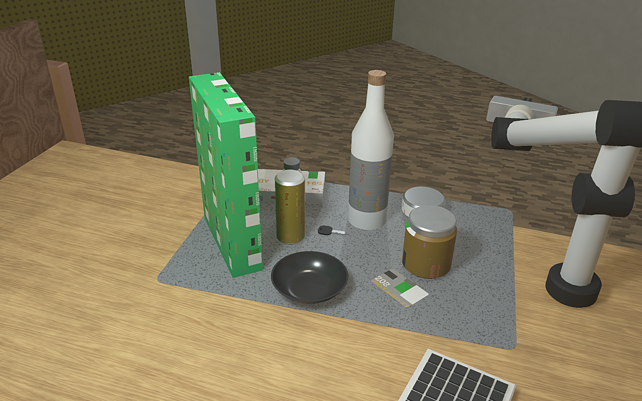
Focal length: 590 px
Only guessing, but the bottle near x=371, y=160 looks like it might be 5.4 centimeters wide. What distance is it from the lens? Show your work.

True size ≈ 7.5 cm
Endpoints: (351, 148), (392, 151)
Apparent size = √((392 − 351)² + (151 − 148)²) = 41 px
Distance from the camera = focal length × true size / apparent size = 590 × 7.5 / 41 = 107.9 cm
